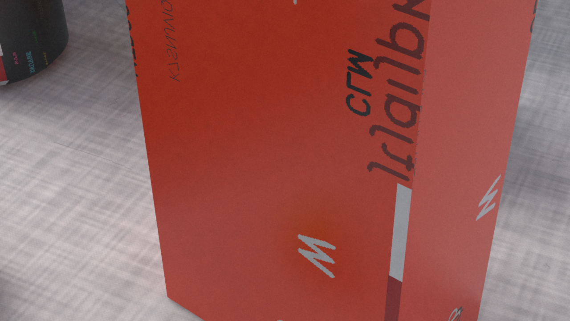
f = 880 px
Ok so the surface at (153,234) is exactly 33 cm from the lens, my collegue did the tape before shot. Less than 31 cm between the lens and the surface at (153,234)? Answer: no
